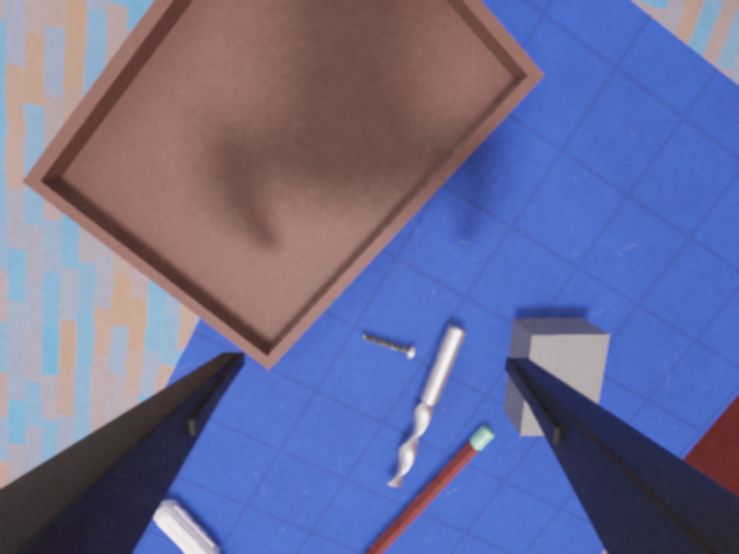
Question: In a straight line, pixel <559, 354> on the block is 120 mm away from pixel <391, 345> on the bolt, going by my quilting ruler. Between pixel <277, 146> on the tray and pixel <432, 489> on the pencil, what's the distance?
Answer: It comes to 298 mm.

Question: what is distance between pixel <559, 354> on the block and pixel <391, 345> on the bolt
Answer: I get 120 mm.

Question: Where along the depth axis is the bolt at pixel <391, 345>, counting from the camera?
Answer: 306 mm.

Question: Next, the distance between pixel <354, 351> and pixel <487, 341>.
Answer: 105 mm

